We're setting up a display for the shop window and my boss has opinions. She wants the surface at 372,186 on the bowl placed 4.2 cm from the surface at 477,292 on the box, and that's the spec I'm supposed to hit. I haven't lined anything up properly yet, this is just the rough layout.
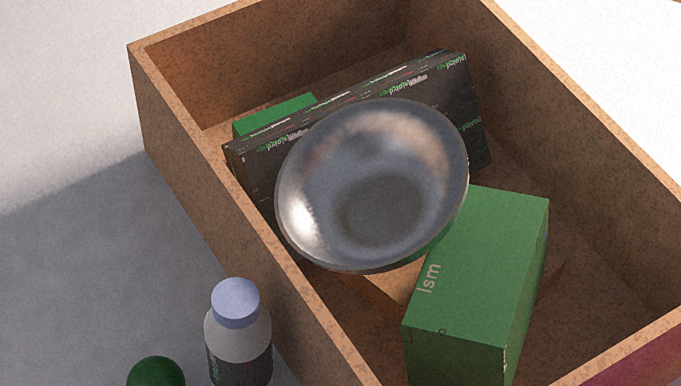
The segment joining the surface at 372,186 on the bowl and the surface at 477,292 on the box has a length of 12.1 cm.
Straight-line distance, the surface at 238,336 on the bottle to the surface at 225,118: 26.4 cm.
